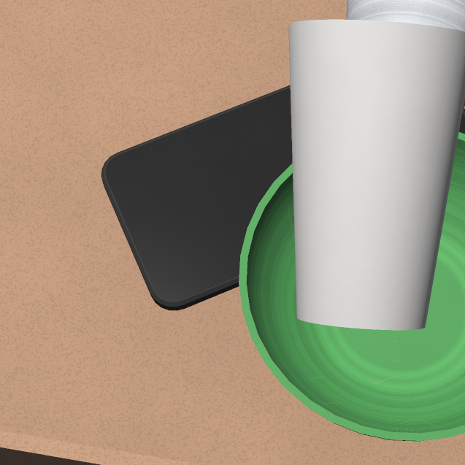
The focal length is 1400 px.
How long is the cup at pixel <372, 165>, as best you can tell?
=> 0.109 meters.
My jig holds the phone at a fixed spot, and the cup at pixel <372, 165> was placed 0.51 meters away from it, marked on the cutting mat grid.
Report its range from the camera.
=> 0.51 meters.
